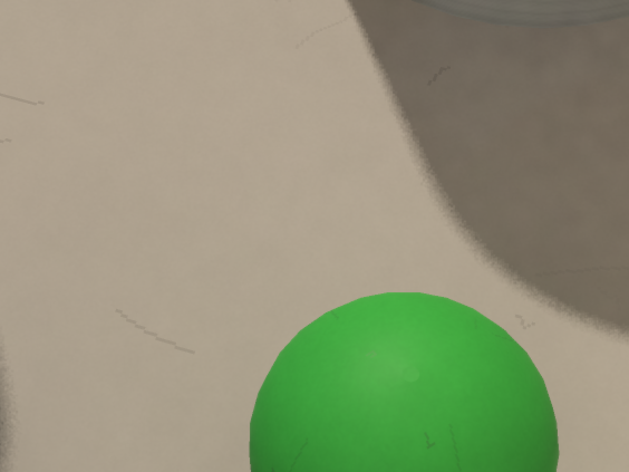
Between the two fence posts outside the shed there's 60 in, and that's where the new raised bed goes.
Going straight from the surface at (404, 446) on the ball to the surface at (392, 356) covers 0.5 in.
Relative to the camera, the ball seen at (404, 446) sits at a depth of 8.2 in.
